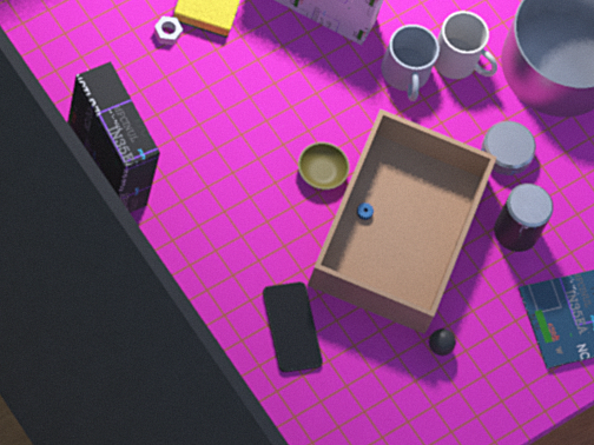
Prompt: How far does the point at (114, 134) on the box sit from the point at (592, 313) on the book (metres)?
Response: 0.82 metres

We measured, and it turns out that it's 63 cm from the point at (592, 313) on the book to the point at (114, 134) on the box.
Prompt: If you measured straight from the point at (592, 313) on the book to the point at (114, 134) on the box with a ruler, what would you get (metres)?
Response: 0.63 metres

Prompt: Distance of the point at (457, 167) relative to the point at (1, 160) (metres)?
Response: 0.57 metres

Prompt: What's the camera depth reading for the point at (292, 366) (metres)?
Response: 3.49 metres

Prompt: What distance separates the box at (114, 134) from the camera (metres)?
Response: 3.42 metres

